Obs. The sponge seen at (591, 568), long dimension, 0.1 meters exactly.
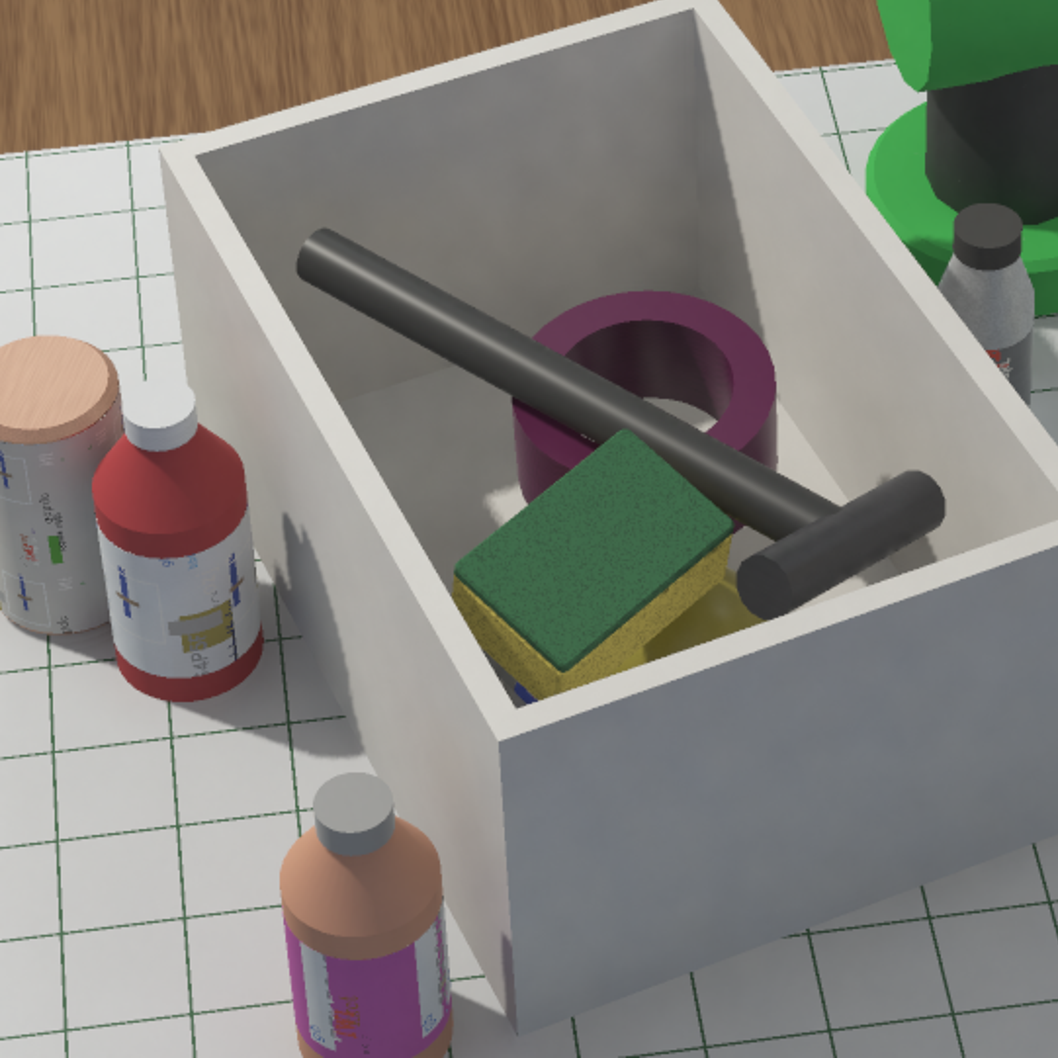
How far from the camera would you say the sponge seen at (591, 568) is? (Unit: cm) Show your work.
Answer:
Real size = 10.0 cm (from the question)
Edges: (489, 654), (692, 485)
Size in pixels = sqrt((692 - 489)^2 + (654 - 485)^2) = 264 px
Focal length ≈ 4340 px
Depth = focal length * real size / size in pixels = 4340 * 10.0 / 264 = 164.4 cm
